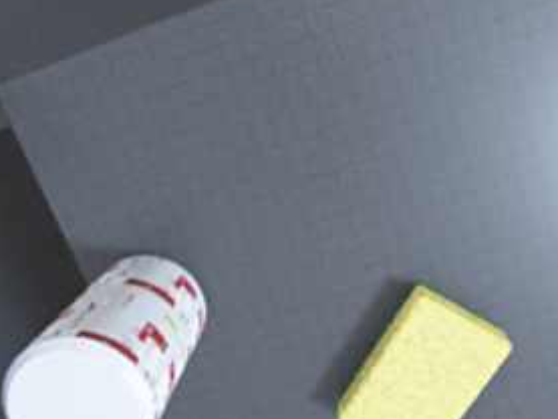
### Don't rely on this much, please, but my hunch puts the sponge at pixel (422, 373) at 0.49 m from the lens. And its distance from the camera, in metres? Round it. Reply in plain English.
The sponge at pixel (422, 373) sits about 0.37 m away.

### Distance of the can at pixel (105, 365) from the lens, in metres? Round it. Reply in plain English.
I'd estimate 0.28 m.

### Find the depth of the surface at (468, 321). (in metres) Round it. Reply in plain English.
Around 0.36 m.

